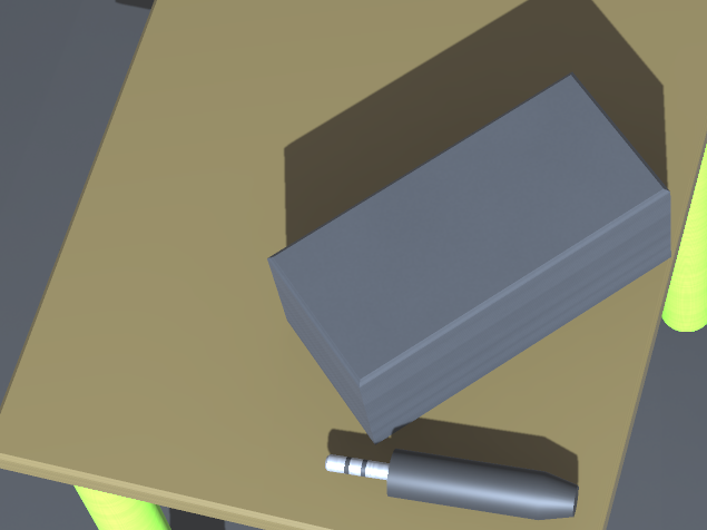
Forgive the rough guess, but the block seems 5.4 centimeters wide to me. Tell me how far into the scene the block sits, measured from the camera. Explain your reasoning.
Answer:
Actual size ~ 4.5 cm
Edge pixels: (420, 165), (534, 343)
Apparent size = sqrt((534 - 420)**2 + (343 - 165)**2) = 211 px
Focal length ~ 2540 px
Distance from the camera = focal length * actual size / apparent size = 2540 * 4.5 / 211 = 54.2 cm
